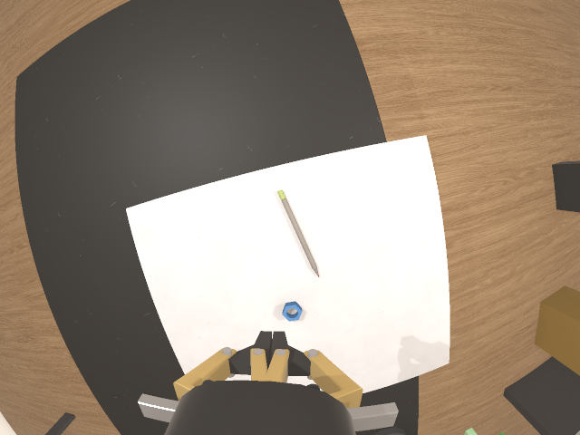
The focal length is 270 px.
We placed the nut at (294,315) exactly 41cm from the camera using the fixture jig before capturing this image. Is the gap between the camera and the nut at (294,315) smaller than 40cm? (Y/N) N
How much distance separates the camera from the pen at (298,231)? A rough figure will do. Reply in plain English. It's 40cm away.
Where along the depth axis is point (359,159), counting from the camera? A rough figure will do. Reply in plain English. 39cm.
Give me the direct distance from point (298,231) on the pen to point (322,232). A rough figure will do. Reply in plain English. It comes to 4cm.
